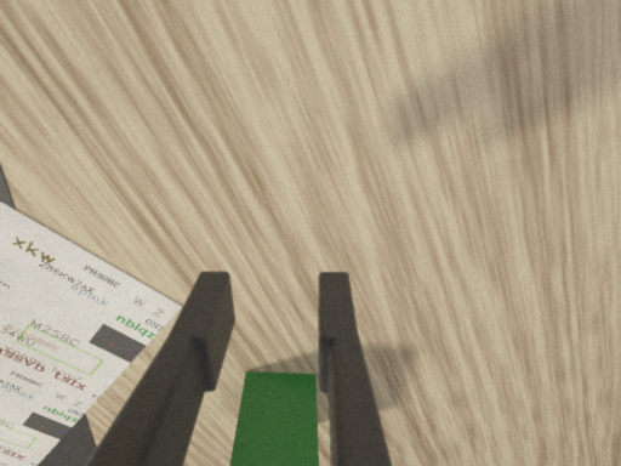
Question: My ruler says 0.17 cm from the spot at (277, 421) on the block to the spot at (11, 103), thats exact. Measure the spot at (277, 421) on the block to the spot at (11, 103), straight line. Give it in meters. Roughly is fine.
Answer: 0.17 cm can't be right. It looks like about 0.17 meters.

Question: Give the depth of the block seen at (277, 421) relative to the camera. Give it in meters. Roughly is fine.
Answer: 0.17 meters.

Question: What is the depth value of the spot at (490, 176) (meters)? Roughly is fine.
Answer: The spot at (490, 176) sits about 0.14 meters away.

